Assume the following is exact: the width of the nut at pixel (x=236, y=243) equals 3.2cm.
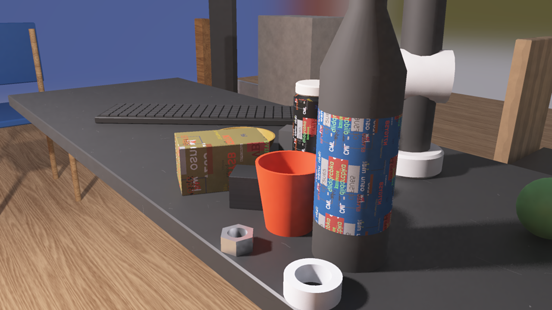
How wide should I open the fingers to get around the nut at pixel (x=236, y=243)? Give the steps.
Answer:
Real size = 3.2 cm, as given
So the width is 3.2 cm.
